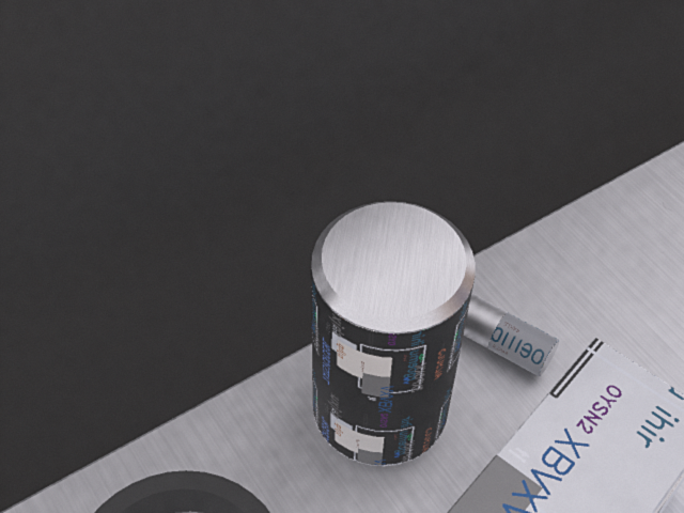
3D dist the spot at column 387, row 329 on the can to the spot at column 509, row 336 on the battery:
0.135 meters
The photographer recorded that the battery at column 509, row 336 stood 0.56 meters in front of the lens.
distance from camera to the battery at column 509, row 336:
0.56 meters
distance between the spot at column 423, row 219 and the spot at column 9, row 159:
0.225 meters
